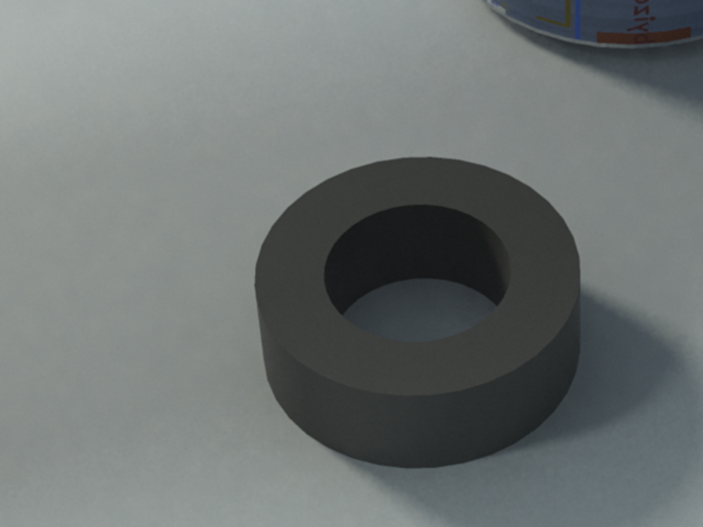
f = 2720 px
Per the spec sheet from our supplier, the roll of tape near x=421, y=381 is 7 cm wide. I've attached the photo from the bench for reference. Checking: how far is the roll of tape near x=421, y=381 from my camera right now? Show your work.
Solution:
True size = 7.0 cm (your figure)
Edge pixels: (258, 312), (579, 312)
Apparent size = 579 − 258 = 321 px
Distance = focal length × true size / apparent size = 2720 × 7.0 / 321 = 59.3 cm
